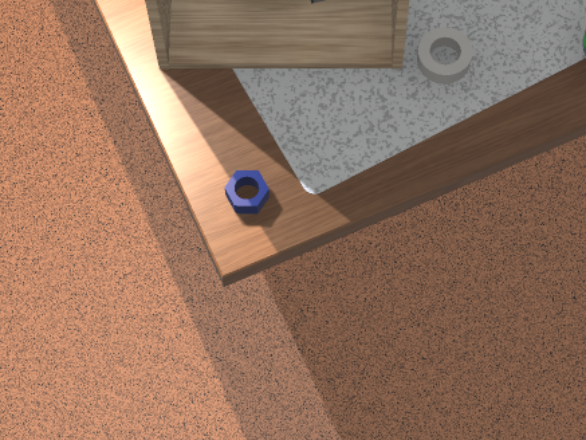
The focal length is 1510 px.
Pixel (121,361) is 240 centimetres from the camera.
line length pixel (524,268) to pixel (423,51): 95 centimetres
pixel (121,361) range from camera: 240 centimetres
